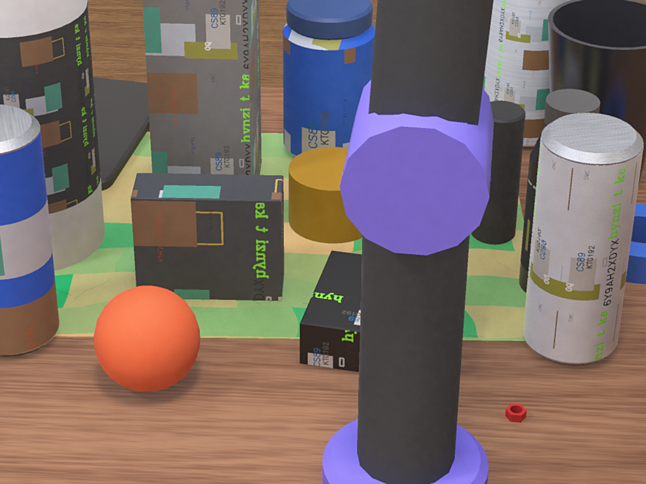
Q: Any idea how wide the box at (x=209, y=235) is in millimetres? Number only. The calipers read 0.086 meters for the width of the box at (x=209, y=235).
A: 86
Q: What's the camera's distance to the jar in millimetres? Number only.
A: 1019
